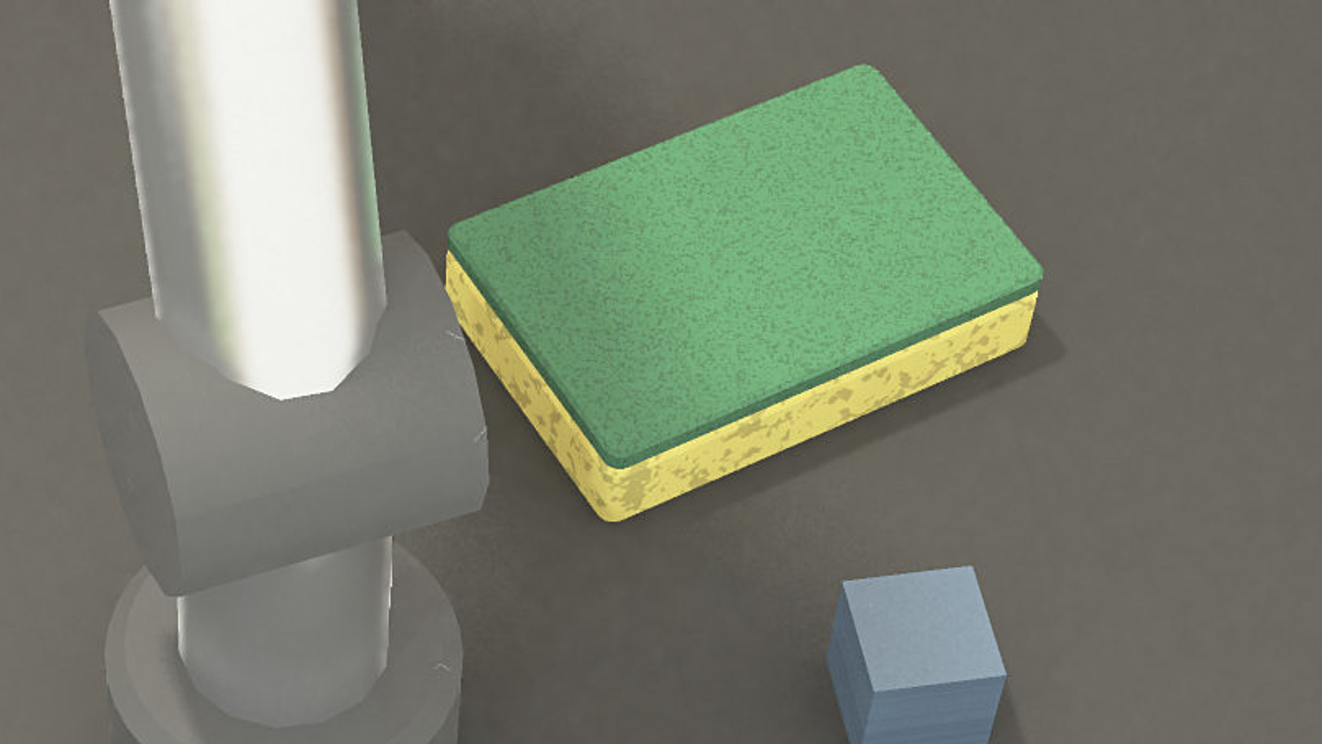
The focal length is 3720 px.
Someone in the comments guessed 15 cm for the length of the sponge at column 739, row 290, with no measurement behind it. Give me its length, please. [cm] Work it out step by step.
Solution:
Depth ≈ 82.0 cm
Edges: (505, 386), (971, 183)
Size in the image = sqrt((971 - 505)^2 + (386 - 183)^2) = 508 px
Actual size = depth * size in the image / focal length = 82.0 * 508 / 3720 = 11.2 cm
